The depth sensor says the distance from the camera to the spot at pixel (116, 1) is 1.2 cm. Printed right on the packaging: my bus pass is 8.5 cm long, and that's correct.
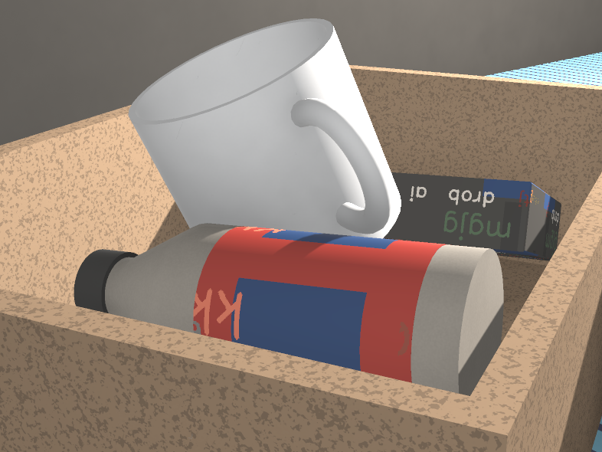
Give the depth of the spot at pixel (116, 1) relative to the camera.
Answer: It looks closer to 78.7 cm, so I'd double-check that 1.2 cm.
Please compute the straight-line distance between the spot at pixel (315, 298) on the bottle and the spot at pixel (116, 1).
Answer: Straight line: 58.9 cm.
